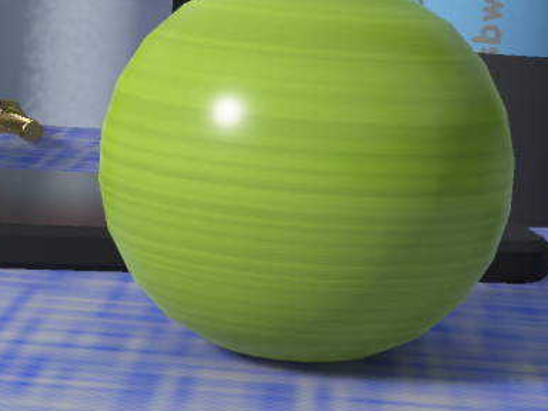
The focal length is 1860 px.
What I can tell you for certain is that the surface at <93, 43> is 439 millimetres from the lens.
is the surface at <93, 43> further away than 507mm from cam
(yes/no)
No.
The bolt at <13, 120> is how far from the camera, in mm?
404mm.
